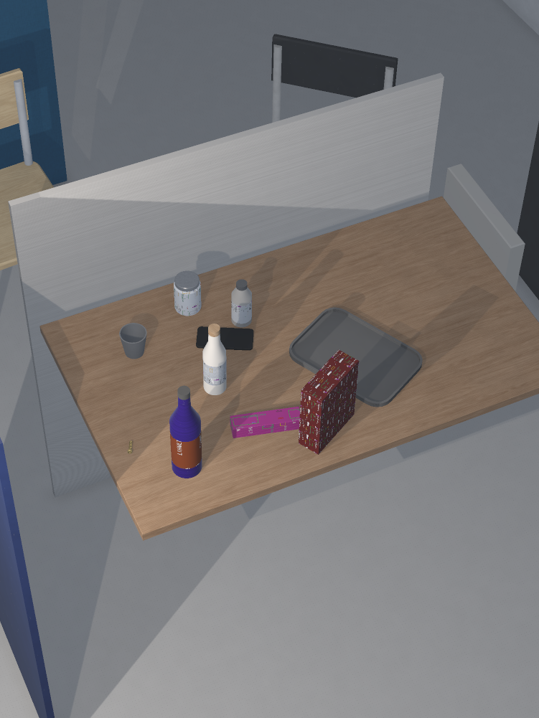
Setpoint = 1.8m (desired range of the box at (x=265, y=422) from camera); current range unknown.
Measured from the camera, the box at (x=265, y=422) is 3.9m away.
